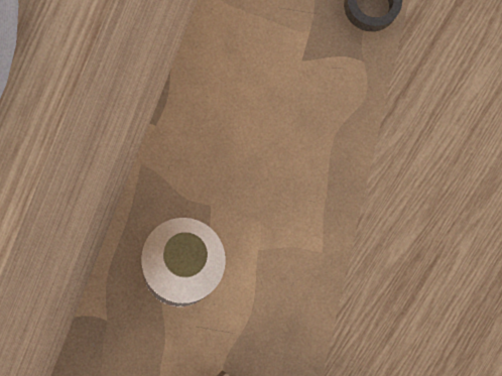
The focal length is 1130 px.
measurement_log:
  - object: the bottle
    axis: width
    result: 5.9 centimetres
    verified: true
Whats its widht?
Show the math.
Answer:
Actual span = 5.9 cm (as stated)
So the width is 5.9 cm.
